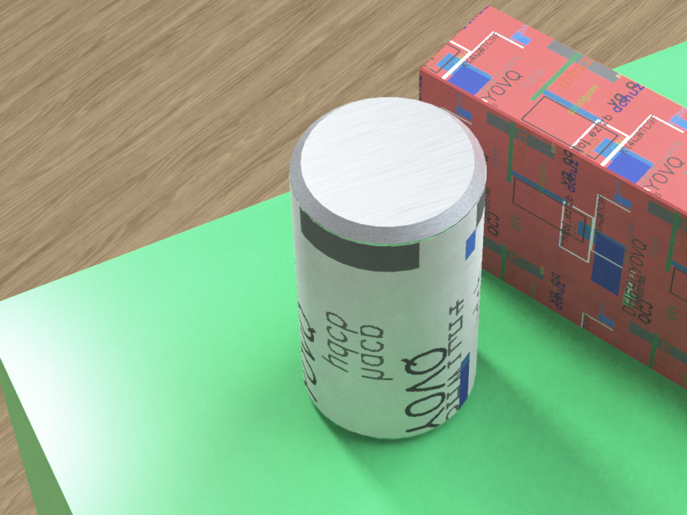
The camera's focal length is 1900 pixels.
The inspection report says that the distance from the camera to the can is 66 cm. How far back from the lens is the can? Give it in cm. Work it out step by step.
Distance from the camera = 66.0 cm (given)
So the depth is 66.0 cm.
